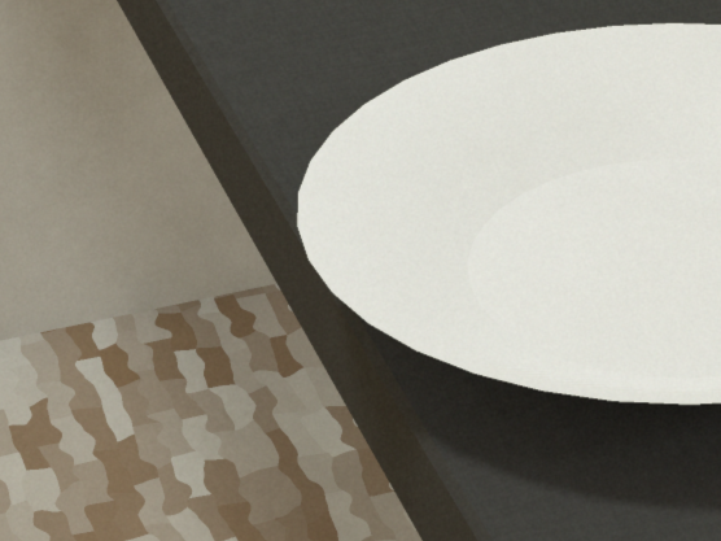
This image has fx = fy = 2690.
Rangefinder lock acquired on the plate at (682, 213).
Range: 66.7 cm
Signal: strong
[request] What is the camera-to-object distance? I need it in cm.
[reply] 66.7 cm
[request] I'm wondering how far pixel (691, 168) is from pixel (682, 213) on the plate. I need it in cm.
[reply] 2.4 cm
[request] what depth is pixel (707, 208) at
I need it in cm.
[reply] 66.9 cm
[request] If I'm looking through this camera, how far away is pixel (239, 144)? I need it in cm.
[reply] 72.7 cm
